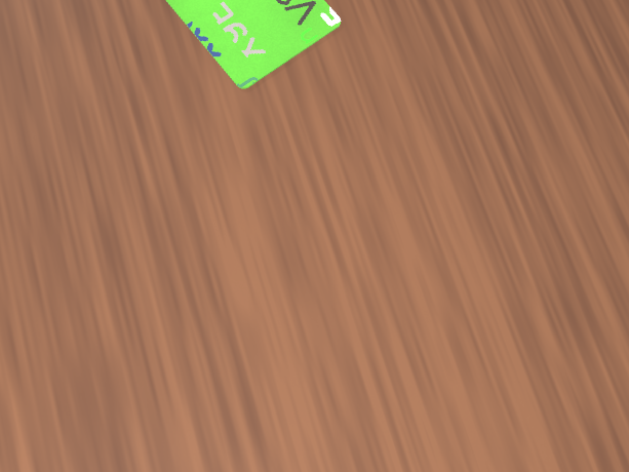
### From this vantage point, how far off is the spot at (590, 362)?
About 21cm.

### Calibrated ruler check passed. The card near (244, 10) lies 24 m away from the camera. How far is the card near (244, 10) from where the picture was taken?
That 24 m doesn't fit this picture. I'd estimate 24cm.

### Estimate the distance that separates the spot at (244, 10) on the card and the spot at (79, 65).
About 7cm.

